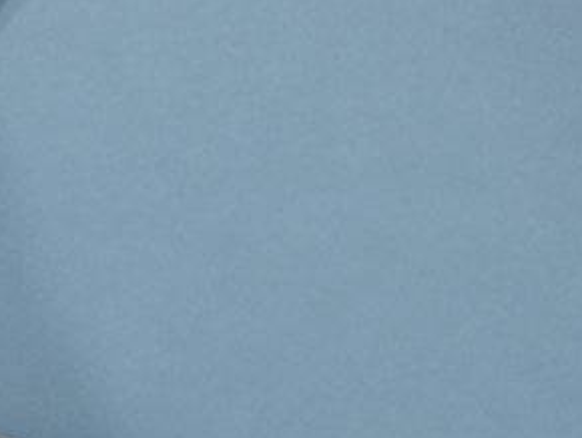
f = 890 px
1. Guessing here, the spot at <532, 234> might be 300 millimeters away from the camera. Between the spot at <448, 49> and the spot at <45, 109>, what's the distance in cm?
Approx. 9.9 centimetres
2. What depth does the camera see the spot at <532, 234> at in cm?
Approx. 23.1 centimetres
